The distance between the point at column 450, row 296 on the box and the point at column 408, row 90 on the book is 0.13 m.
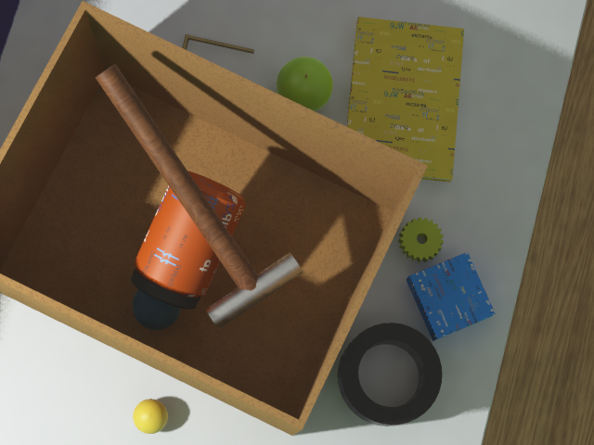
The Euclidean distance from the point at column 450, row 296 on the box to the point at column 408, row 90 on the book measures 0.13 m.
